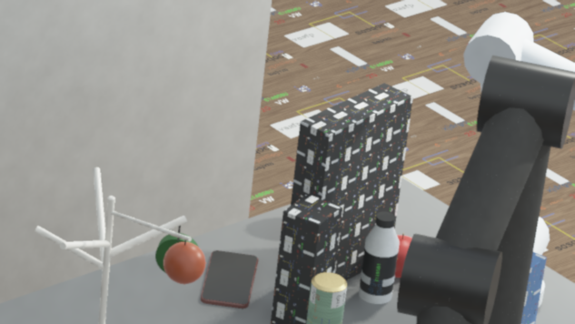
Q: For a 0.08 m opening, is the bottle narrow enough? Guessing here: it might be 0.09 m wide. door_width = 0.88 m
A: Yes
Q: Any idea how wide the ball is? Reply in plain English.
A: roughly 0.05 m
